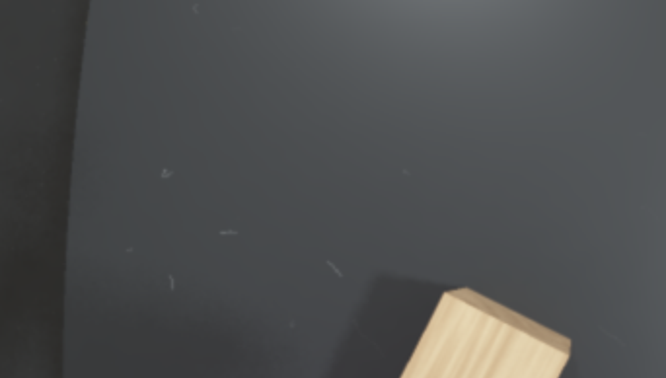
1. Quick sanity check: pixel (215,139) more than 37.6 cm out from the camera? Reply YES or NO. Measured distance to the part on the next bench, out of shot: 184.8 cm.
NO
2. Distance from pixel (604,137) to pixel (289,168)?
about 12.5 cm
